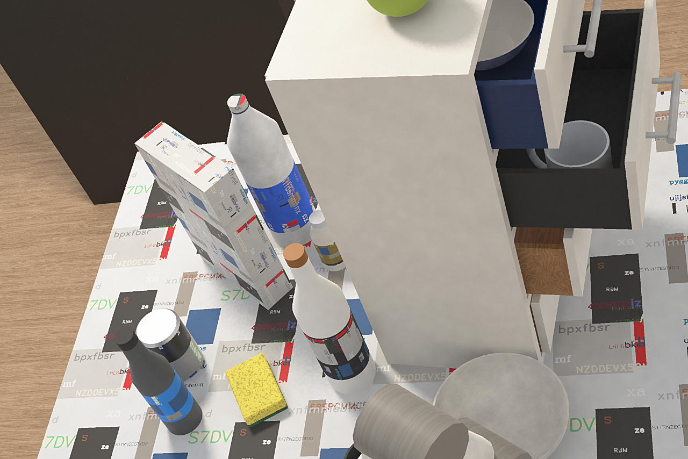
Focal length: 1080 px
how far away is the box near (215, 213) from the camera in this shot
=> 5.3 feet
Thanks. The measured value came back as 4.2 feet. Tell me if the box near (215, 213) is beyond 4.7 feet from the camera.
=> no
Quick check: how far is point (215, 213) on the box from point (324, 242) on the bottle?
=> 0.6 feet
